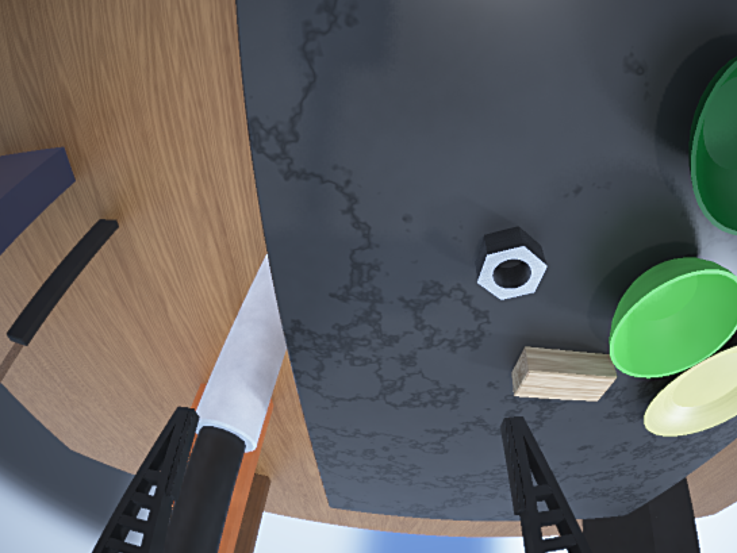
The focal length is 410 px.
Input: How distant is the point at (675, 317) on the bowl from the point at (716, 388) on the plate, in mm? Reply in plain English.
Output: 170 millimetres
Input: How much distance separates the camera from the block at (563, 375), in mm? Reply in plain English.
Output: Roughly 287 millimetres.
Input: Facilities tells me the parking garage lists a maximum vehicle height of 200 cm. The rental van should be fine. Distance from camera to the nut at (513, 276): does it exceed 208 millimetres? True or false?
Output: true
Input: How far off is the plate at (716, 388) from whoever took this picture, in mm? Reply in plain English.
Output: The camera is 314 millimetres from the plate at (716, 388).
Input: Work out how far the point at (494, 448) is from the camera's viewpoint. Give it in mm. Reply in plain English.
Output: I'd say 437 millimetres.
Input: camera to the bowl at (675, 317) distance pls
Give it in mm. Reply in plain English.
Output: Estimated at 255 millimetres.
